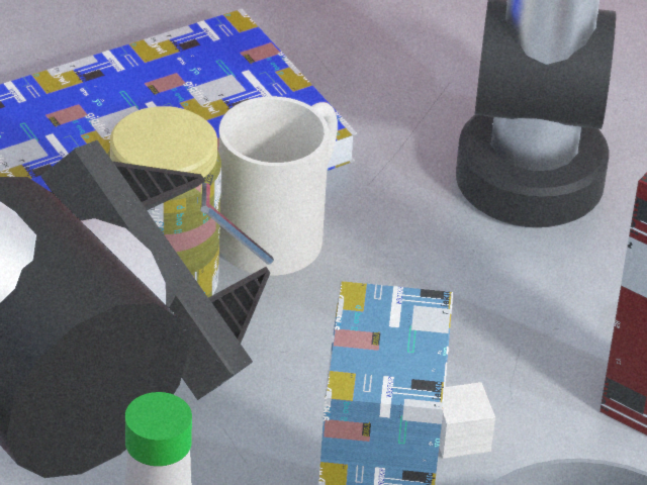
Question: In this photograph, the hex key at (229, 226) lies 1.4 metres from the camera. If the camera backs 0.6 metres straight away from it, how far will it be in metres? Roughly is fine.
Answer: 2 metres

